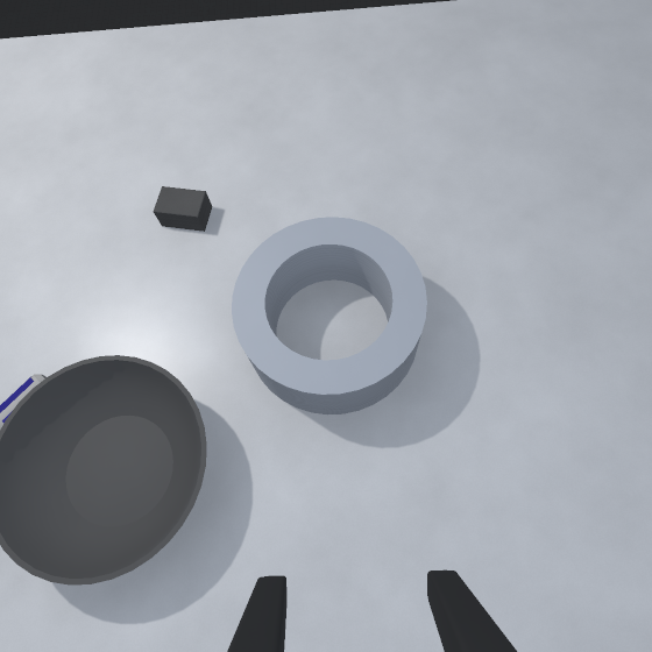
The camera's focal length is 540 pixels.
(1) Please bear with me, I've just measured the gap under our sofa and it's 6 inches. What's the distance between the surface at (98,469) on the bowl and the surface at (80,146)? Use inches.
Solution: 10.5
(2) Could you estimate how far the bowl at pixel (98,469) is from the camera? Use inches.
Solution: 13
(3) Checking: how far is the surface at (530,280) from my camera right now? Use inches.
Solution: 14.5
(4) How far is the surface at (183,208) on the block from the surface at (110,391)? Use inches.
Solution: 5.4
